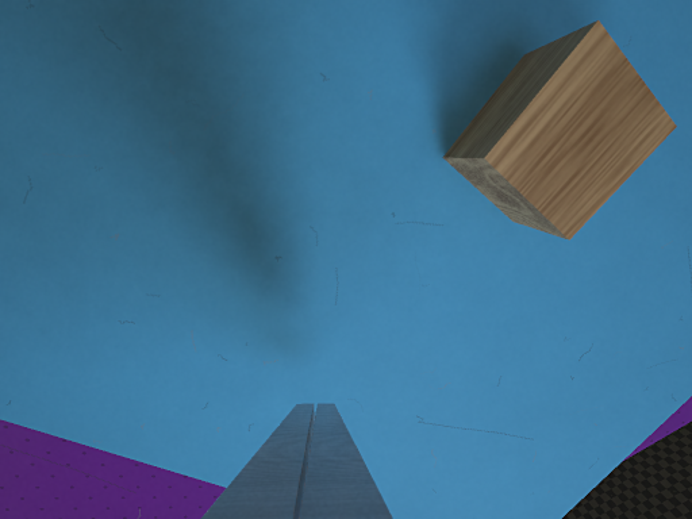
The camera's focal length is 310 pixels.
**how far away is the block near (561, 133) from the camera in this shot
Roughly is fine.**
Roughly 0.08 m from the viewpoint.

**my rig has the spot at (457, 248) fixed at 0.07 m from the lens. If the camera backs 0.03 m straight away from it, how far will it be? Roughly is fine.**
That comes to 0.1 m.

